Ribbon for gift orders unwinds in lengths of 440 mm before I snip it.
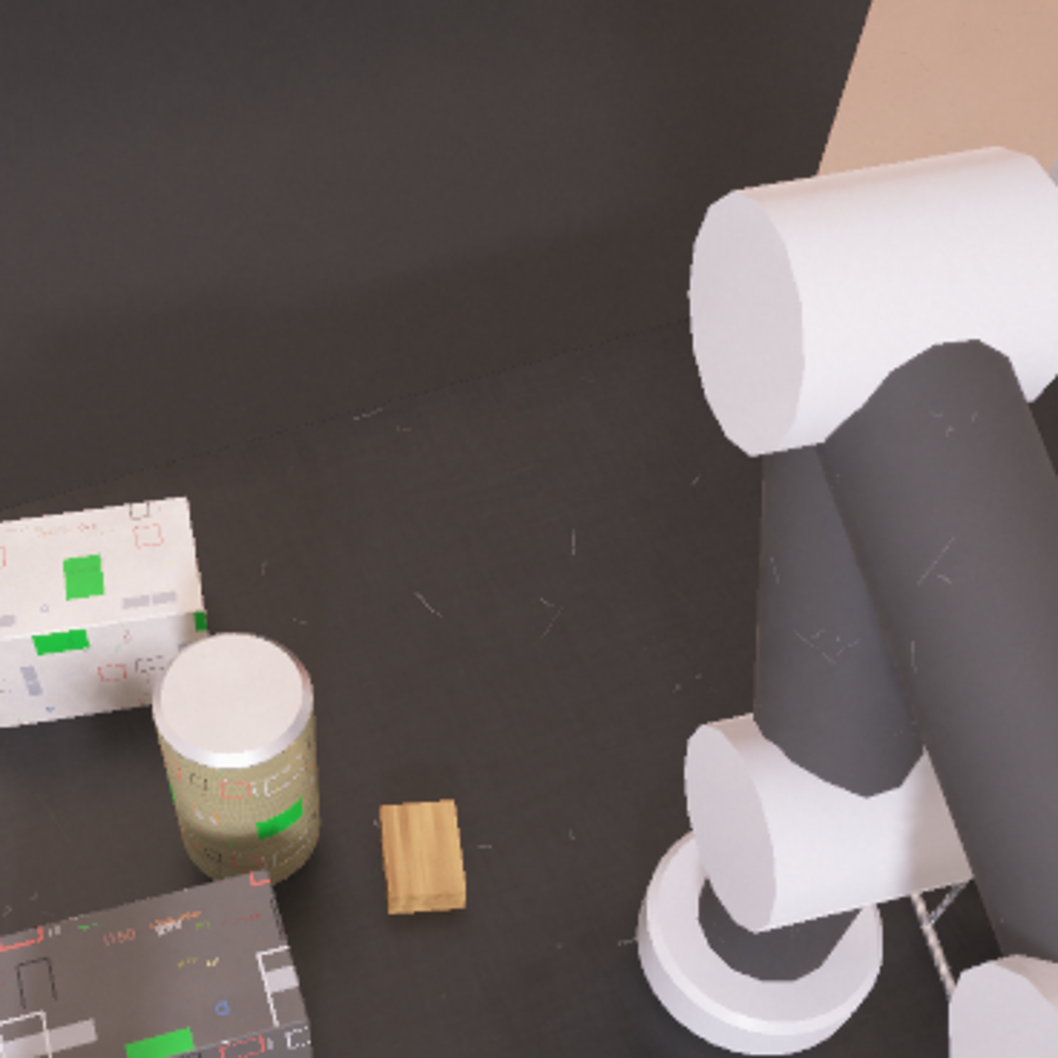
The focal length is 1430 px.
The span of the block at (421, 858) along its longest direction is 50 mm.
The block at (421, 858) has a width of 35 mm.
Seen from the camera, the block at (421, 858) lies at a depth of 659 mm.
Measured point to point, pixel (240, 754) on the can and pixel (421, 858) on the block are 128 mm apart.
